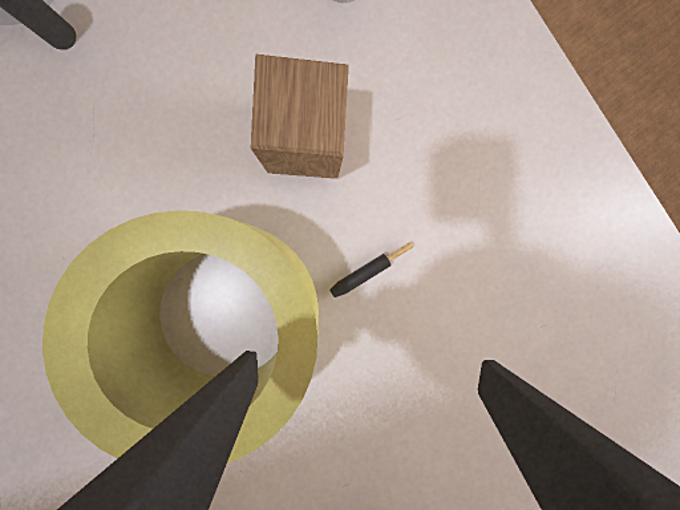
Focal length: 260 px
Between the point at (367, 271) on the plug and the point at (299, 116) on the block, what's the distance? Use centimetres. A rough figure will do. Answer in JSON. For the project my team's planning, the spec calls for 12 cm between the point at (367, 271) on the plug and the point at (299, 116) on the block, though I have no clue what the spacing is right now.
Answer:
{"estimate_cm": 9}
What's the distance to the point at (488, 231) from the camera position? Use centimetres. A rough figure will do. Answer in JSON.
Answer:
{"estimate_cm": 17}
